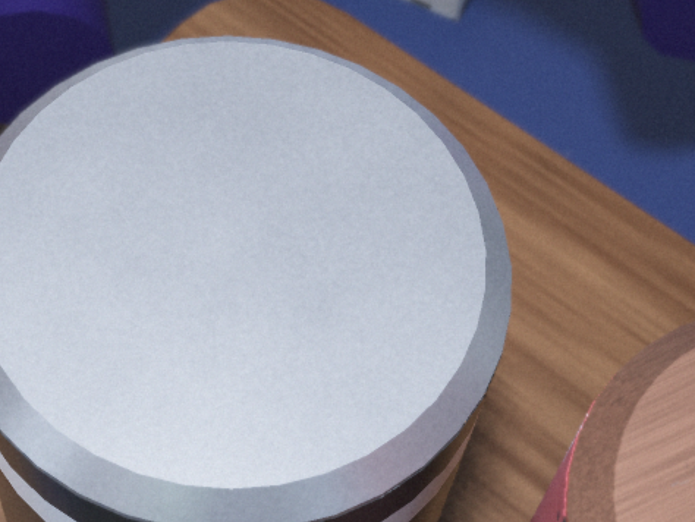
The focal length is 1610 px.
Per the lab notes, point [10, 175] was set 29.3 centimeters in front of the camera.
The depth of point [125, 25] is 94.6 centimeters.
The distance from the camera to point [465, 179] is 30 centimeters.
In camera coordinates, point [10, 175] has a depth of 29.3 centimeters.
